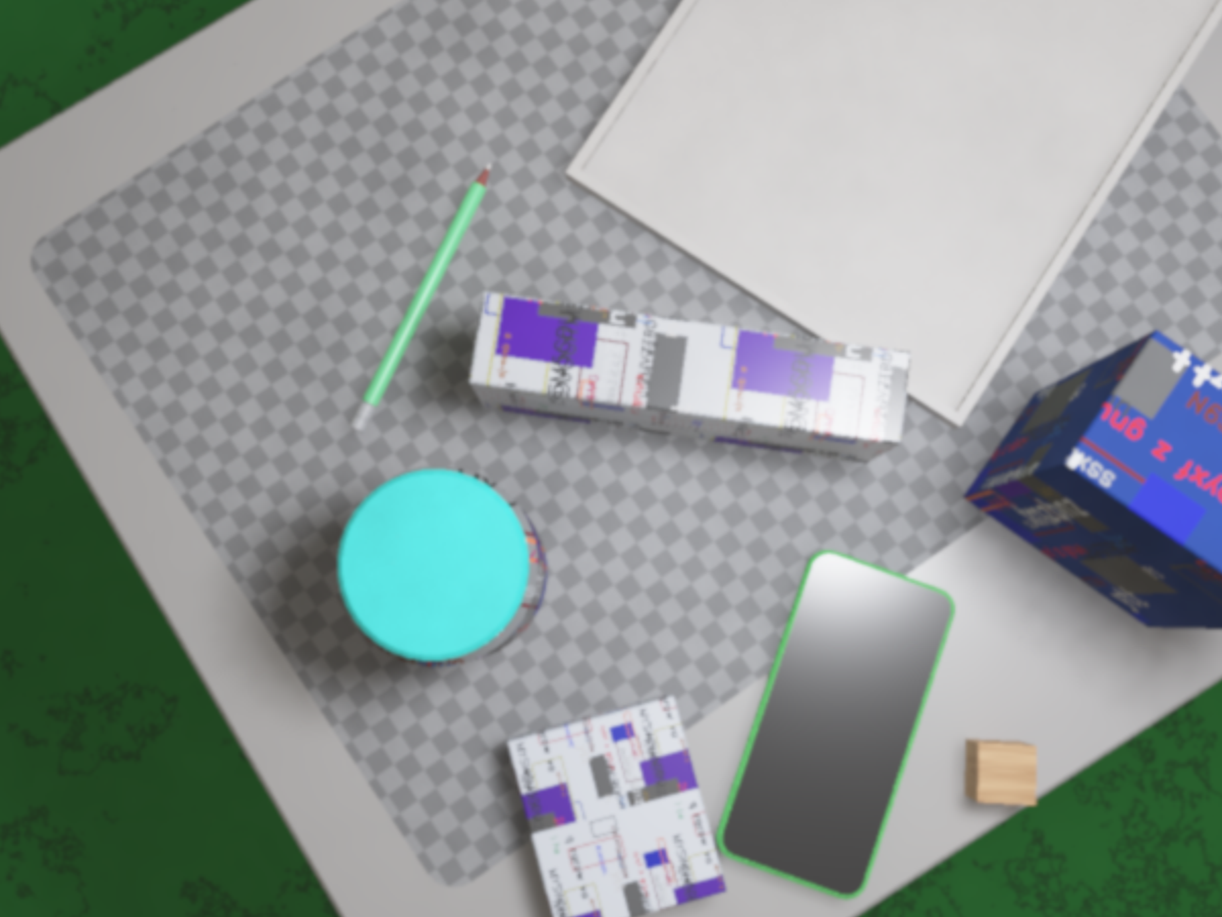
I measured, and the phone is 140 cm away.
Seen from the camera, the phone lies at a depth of 140 cm.
